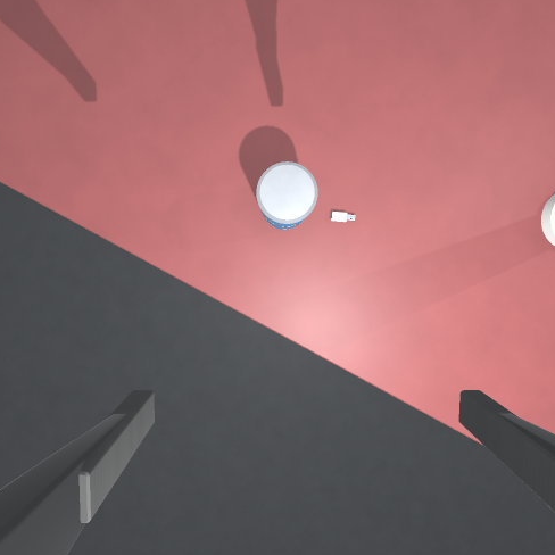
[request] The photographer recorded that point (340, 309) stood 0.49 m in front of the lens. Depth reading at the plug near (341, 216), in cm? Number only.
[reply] 46.8
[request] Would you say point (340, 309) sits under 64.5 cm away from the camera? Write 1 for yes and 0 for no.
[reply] 1
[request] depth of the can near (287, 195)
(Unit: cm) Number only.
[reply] 35.5
